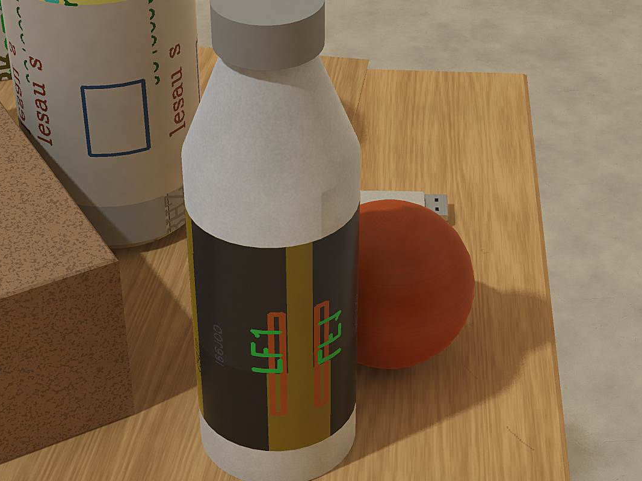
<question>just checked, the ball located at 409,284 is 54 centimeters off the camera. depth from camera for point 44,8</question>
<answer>Roughly 57 centimeters</answer>
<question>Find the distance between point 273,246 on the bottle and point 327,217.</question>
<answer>Roughly 2 centimeters</answer>
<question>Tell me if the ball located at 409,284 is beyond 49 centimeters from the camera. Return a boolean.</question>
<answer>True</answer>
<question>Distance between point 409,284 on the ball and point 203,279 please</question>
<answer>Roughly 8.9 centimeters</answer>
